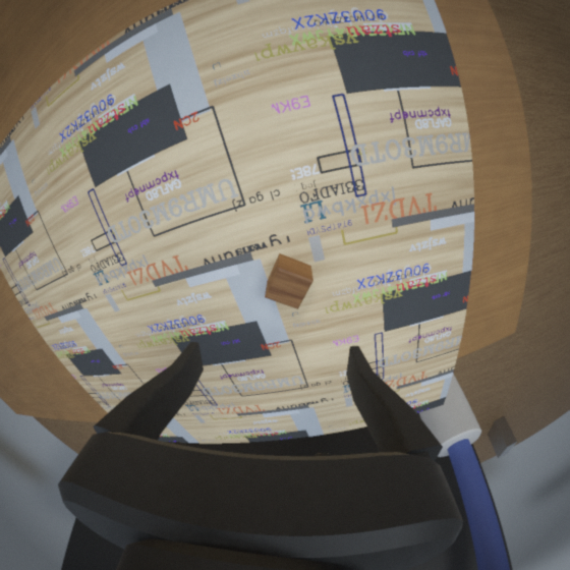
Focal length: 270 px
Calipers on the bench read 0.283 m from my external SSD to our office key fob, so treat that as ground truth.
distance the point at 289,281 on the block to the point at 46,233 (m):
0.219
